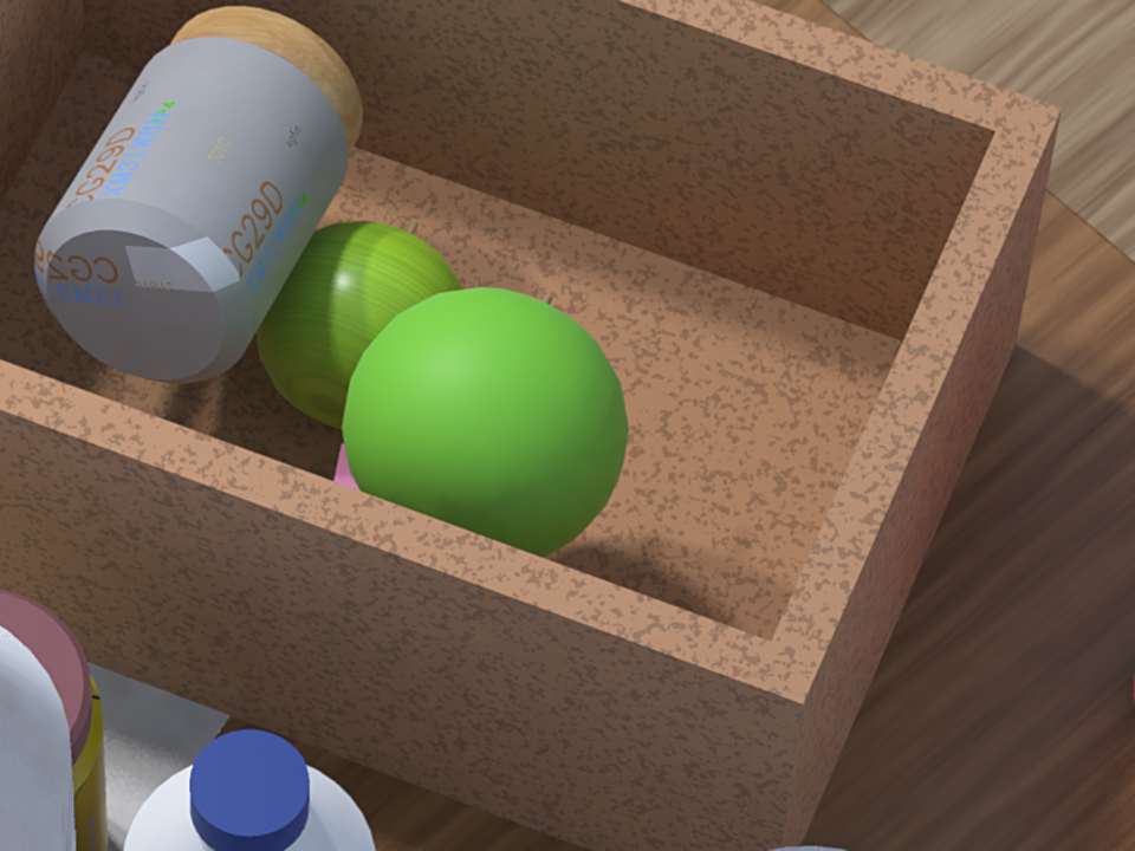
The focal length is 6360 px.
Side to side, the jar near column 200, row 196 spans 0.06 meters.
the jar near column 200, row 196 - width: 0.06 meters
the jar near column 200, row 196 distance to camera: 1.63 meters
